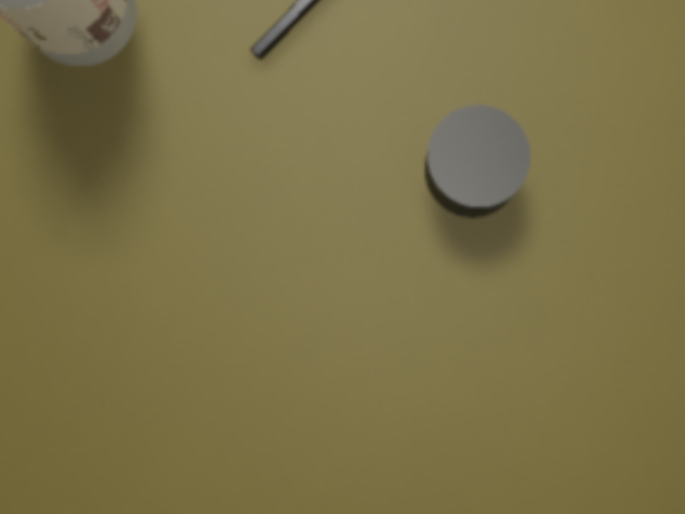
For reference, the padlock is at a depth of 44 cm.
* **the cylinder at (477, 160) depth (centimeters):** 33.1
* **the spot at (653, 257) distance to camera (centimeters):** 35.3
